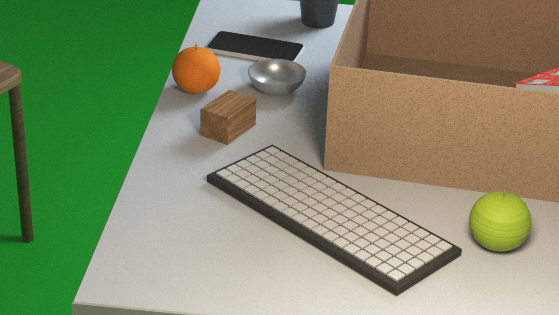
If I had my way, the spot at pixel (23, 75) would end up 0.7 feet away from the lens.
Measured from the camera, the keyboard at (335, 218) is 5.4 feet away.
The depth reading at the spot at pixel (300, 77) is 6.5 feet.
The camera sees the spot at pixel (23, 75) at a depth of 12.1 feet.
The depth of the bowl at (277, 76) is 6.6 feet.
